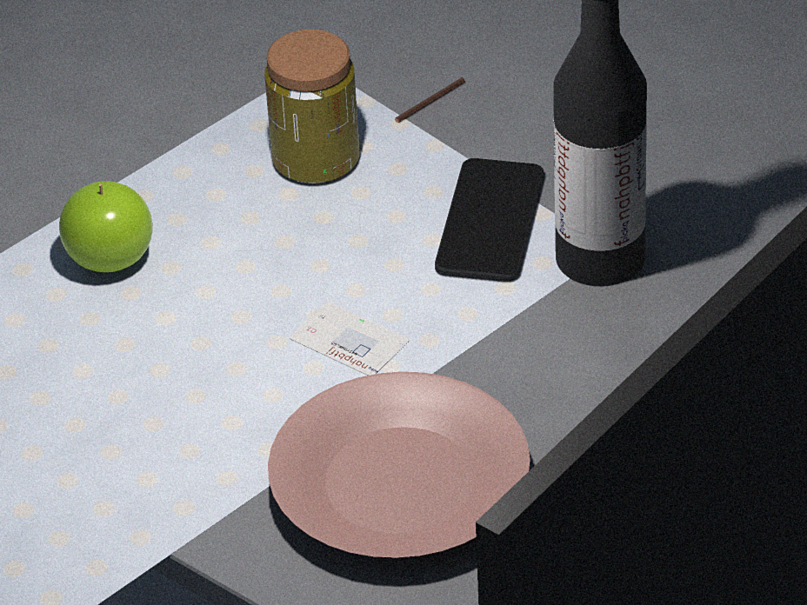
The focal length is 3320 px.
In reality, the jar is 0.08 m wide.
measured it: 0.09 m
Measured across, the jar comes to 0.09 m.
